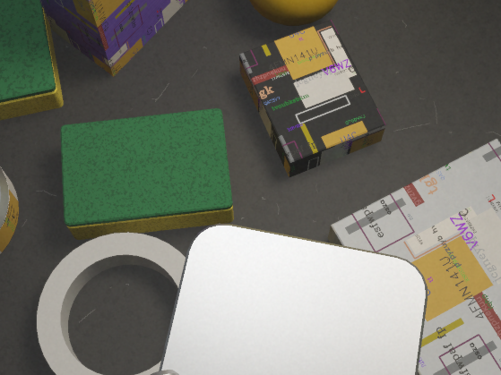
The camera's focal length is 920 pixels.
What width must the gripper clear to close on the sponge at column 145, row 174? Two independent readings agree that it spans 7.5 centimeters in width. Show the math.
Physical span = 7.5 cm (your figure)
No estimate is needed, so the answer is 7.5 cm.
